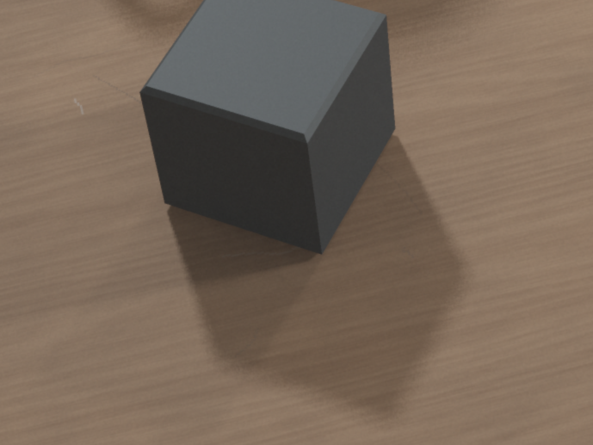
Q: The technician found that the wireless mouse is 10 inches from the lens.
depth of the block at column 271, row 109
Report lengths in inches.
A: 19.3 inches
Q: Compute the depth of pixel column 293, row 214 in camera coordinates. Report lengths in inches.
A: 20.1 inches
